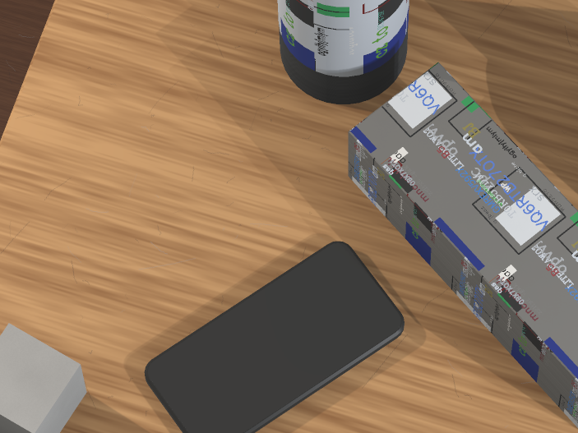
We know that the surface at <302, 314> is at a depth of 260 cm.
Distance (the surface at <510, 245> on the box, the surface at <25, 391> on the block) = 38 cm
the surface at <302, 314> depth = 260 cm
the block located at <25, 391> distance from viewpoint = 252 cm
